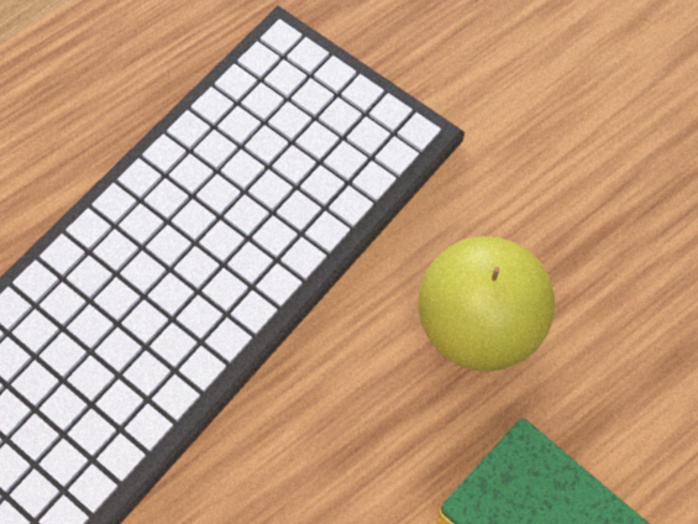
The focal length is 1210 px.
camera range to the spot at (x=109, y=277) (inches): 23.6
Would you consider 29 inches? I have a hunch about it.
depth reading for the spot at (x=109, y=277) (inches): 23.6
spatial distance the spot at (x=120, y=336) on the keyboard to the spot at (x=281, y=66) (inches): 6.9
